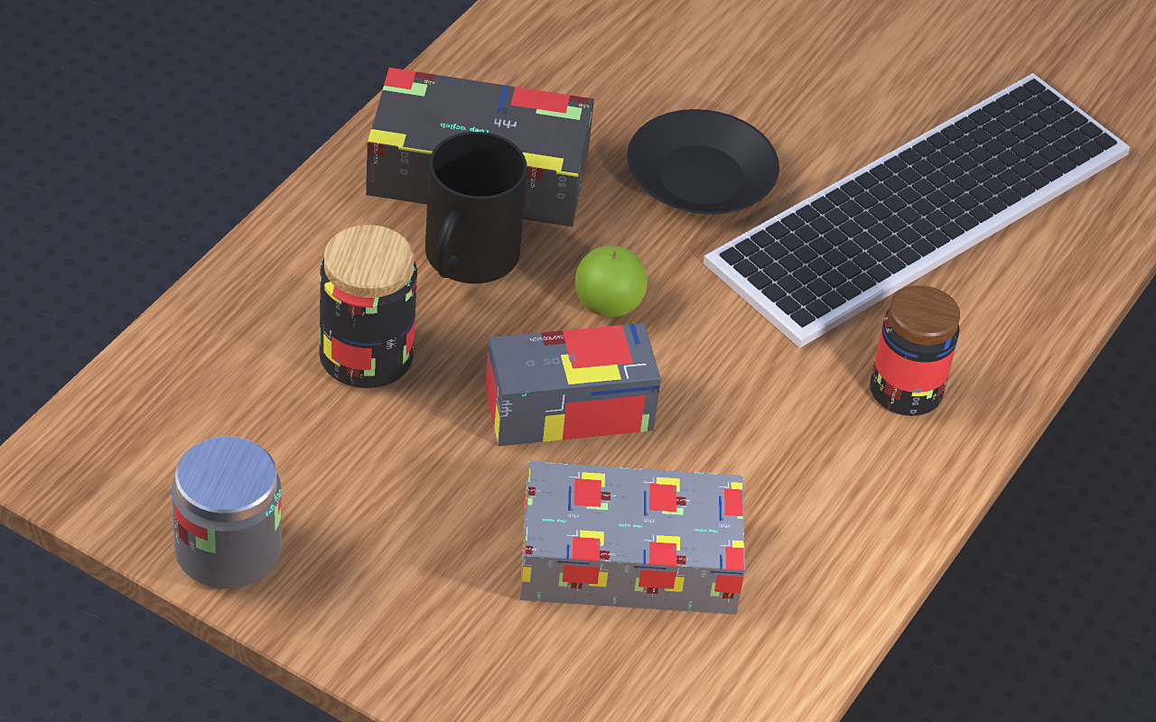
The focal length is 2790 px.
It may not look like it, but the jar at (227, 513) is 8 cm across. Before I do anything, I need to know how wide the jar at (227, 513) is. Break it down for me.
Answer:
Physical span ≈ 8.0 cm (given)
Answer: 8.0 cm
